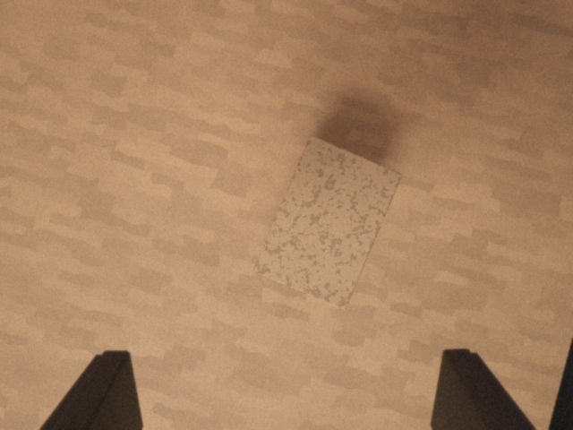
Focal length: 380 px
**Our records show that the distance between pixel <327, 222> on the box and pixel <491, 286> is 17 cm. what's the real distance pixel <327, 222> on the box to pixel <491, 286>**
Straight line: 17 cm.

